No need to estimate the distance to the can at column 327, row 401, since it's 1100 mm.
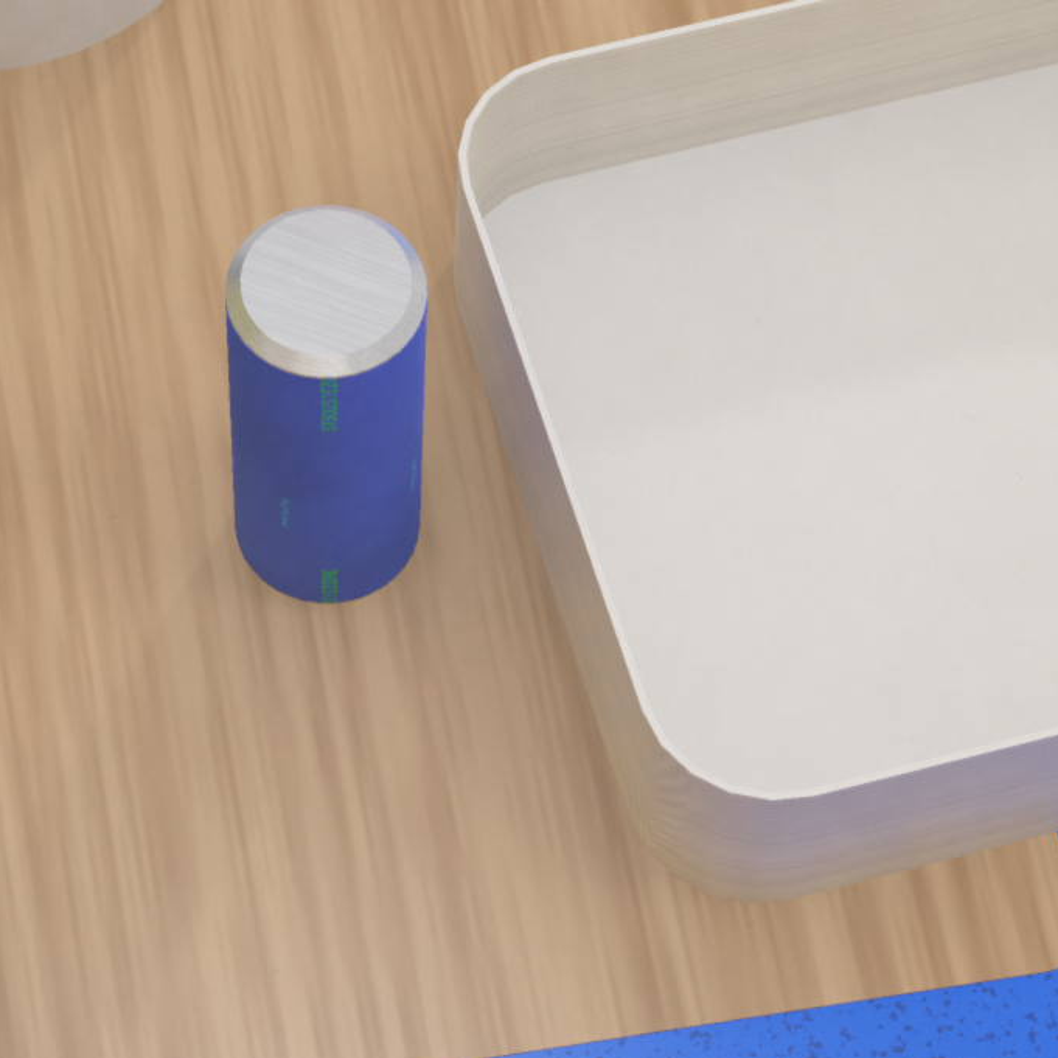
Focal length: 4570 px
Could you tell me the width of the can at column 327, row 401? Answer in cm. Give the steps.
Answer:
Distance from the camera = 110.0 cm, as given
Edges: (230, 404), (423, 404)
Size in pixels = 423 - 230 = 193 px
True size = distance from the camera * size in pixels / focal length = 110.0 * 193 / 4570 = 4.6 cm
